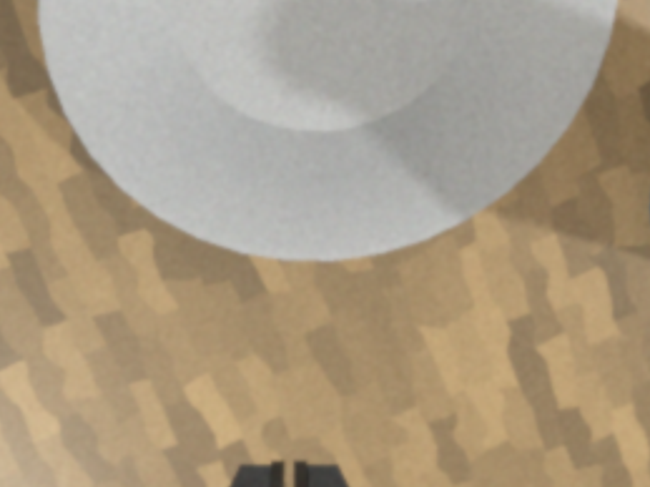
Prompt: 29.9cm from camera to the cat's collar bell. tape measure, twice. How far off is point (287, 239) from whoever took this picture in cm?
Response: approx. 37.1cm

